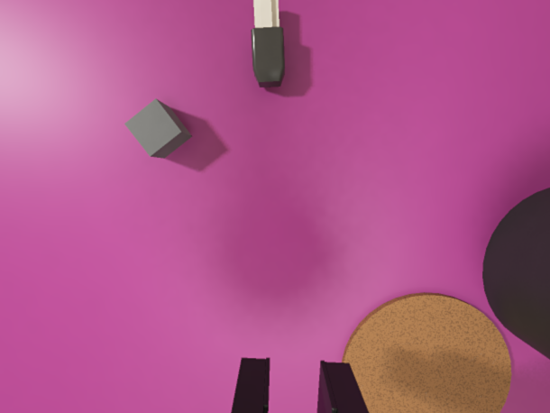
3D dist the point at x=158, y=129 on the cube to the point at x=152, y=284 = 8 cm
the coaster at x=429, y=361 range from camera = 18 cm
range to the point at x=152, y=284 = 18 cm
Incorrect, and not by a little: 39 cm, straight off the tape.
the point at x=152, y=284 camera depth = 39 cm
